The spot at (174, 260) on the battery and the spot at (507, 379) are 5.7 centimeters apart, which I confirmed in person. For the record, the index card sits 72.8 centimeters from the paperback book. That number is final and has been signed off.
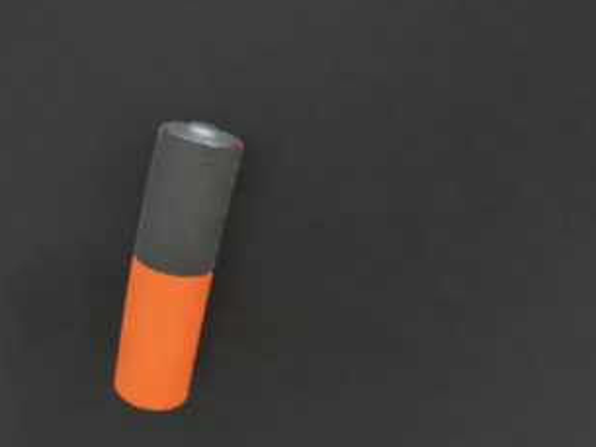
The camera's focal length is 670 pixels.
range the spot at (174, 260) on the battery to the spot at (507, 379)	5.7 centimeters
